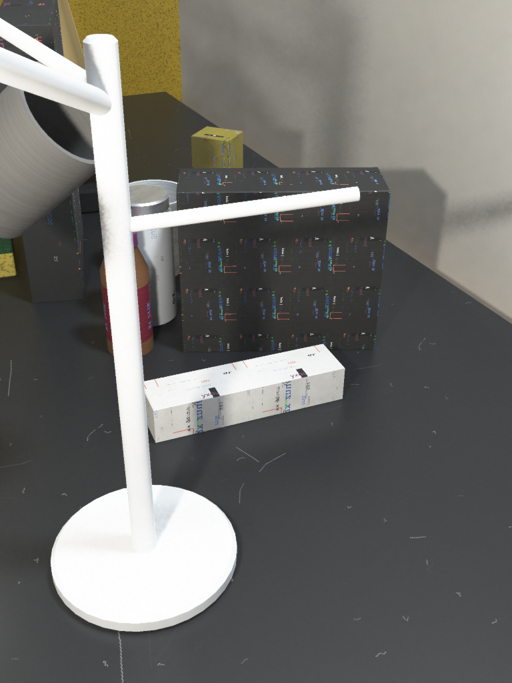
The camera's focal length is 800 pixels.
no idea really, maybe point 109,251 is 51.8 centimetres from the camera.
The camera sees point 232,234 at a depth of 74.1 centimetres.
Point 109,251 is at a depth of 43.6 centimetres.
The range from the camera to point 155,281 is 81.3 centimetres.
